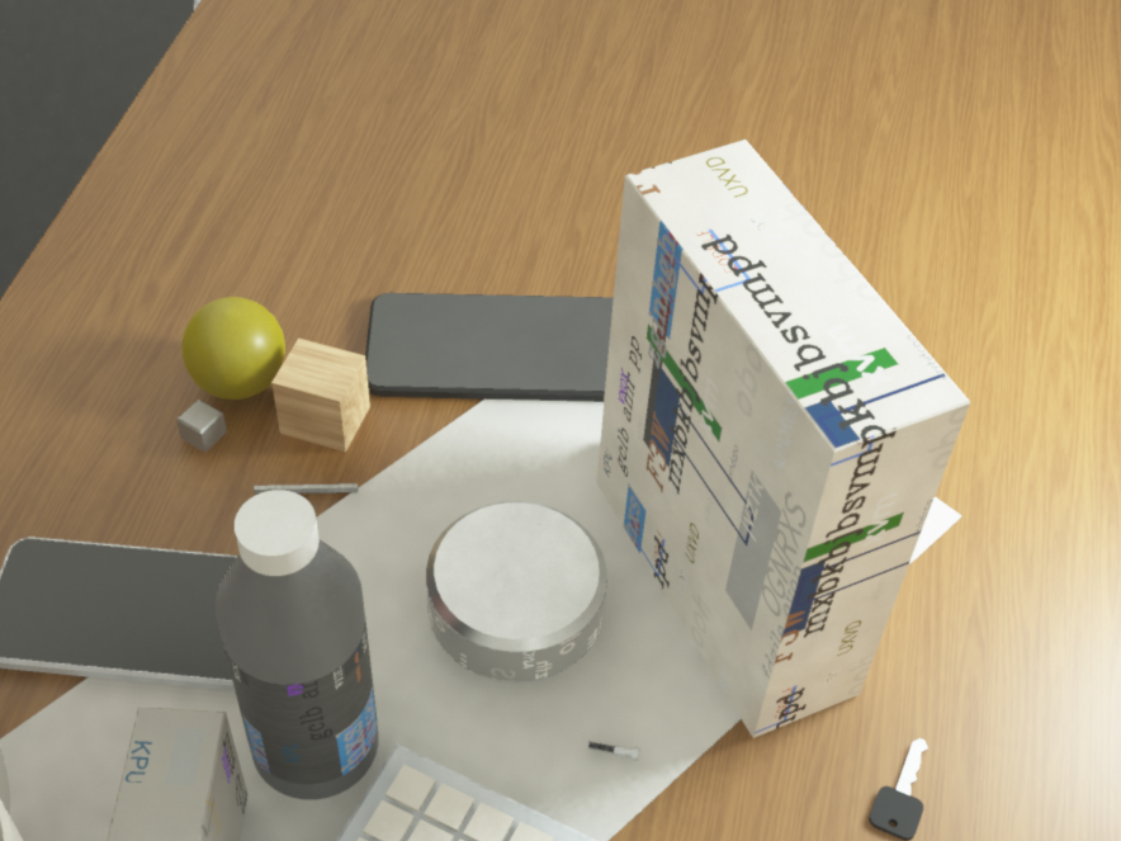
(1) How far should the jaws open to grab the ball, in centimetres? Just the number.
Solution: 5.2
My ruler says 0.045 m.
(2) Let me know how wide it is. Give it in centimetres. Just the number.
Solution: 4.5
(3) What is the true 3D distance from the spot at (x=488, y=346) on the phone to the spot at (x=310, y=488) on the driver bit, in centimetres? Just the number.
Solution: 11.5
